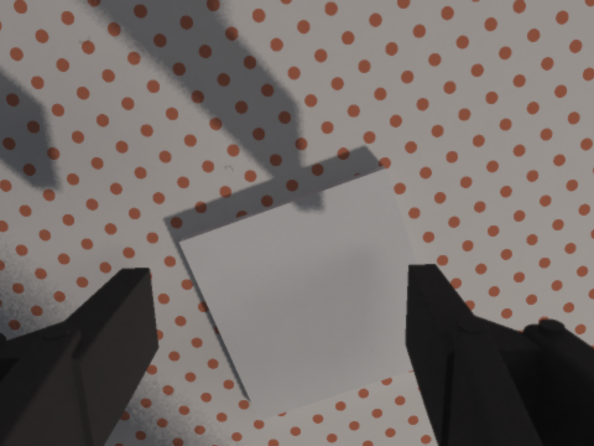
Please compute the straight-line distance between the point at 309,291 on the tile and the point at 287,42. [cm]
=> Around 7.6 centimeters.
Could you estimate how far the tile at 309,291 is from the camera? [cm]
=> Around 16.9 centimeters.
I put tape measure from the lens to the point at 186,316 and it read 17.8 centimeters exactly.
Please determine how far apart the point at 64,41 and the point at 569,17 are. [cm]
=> Around 14.7 centimeters.
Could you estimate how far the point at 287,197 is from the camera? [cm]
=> Around 16.7 centimeters.
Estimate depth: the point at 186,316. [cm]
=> 17.8 centimeters.
